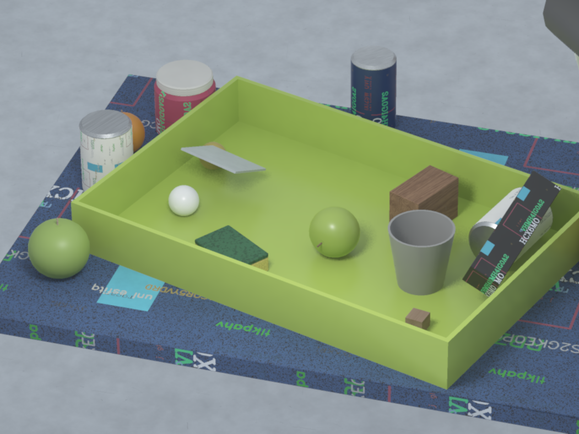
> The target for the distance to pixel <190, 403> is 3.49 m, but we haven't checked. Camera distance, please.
5.27 m
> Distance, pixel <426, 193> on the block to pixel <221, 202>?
0.3 m
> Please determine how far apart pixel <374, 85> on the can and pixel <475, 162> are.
0.22 m
